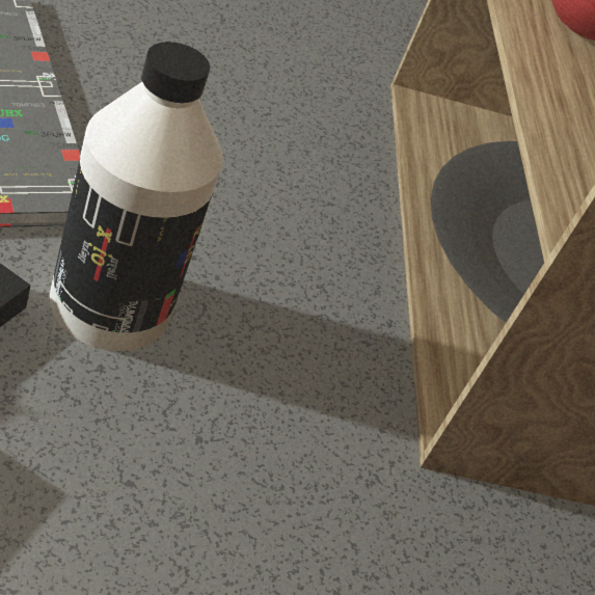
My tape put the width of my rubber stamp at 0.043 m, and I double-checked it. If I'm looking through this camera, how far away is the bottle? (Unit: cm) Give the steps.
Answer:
Actual size ≈ 6.6 cm
Opposite edges: (75, 180), (206, 211)
Size in the image = √((206 − 75)² + (211 − 180)²) = 135 px
Focal length ≈ 1090 px
Distance = focal length × actual size / size in the image = 1090 × 6.6 / 135 = 53.3 cm
